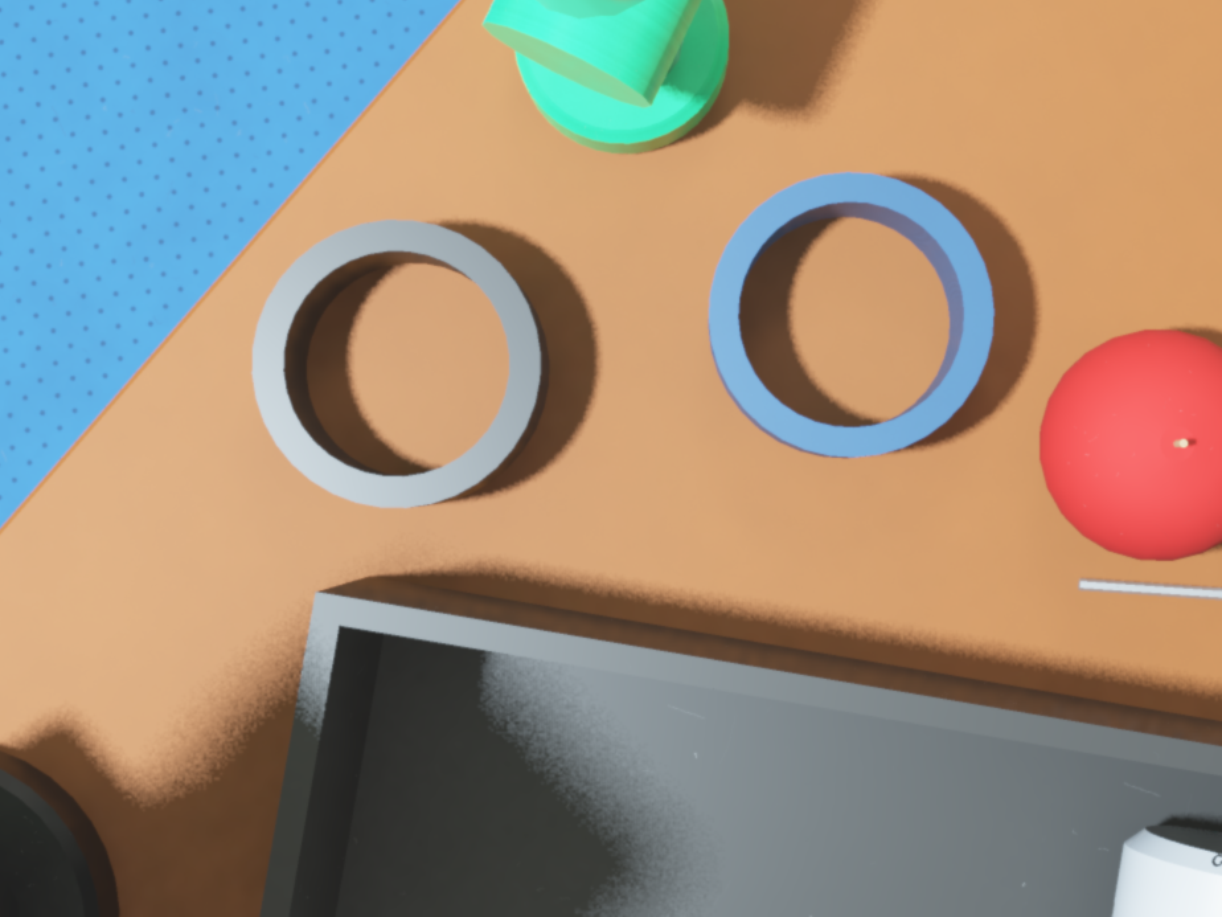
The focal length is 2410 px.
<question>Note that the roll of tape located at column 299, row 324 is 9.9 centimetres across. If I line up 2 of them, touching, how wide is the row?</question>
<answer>19.8 centimetres</answer>
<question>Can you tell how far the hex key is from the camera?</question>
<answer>About 85.1 centimetres</answer>
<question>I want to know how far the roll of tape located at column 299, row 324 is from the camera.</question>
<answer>About 82.4 centimetres</answer>
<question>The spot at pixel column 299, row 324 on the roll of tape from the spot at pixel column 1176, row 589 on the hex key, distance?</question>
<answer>About 32 centimetres</answer>
